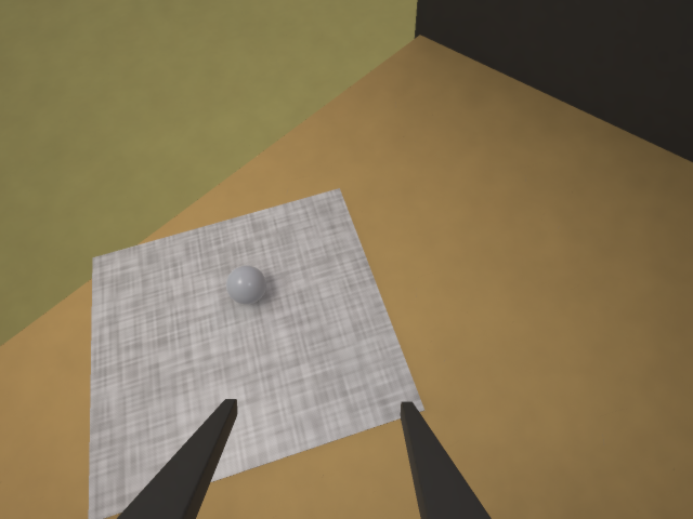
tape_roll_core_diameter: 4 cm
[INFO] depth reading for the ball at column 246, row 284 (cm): 46
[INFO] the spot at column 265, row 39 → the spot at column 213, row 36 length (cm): 30
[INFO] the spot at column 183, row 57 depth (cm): 214
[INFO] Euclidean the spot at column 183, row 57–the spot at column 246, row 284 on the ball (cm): 213
